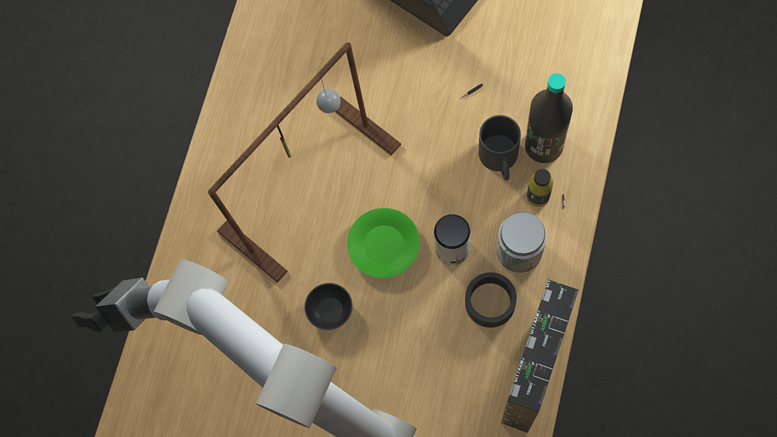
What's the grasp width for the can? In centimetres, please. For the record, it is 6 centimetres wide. The width of the can is 6 centimetres.
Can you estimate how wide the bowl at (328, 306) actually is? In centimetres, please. Width-wise, the bowl at (328, 306) comes in at 8 centimetres.
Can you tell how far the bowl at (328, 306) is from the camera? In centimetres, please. The z-distance from the camera to the bowl at (328, 306) is 194 centimetres.
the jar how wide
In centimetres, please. The physical width of the jar comes out to 8 centimetres.
